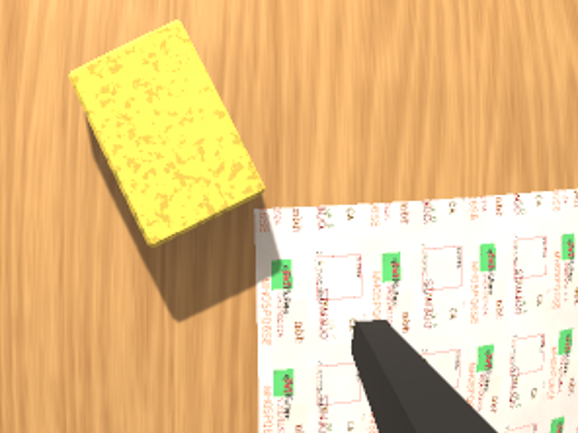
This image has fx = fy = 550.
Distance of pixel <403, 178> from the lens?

0.294 metres

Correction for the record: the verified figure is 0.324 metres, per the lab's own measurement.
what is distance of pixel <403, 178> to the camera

0.324 metres

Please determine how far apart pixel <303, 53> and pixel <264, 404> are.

0.21 metres

